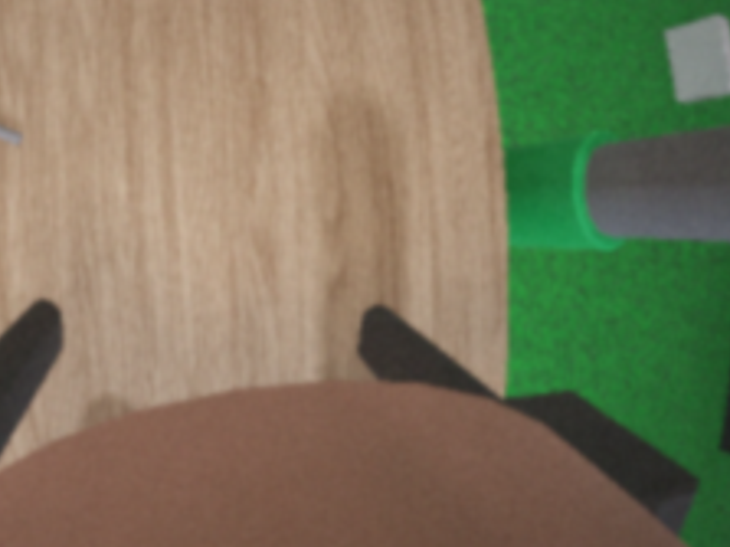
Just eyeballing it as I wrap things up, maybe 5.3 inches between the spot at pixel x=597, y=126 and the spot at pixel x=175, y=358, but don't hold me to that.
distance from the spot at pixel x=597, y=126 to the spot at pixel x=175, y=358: 68.7 inches
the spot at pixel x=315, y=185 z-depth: 12.6 inches
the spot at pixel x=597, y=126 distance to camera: 67.3 inches
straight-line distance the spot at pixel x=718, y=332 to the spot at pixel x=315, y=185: 99.1 inches
